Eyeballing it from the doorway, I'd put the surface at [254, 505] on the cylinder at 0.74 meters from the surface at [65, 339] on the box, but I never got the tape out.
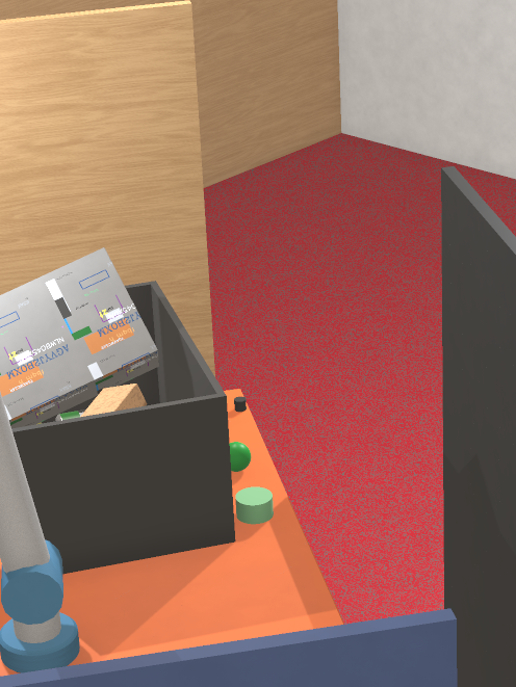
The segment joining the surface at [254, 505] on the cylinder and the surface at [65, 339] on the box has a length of 0.34 meters.
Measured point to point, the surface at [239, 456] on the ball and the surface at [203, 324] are 0.59 meters apart.
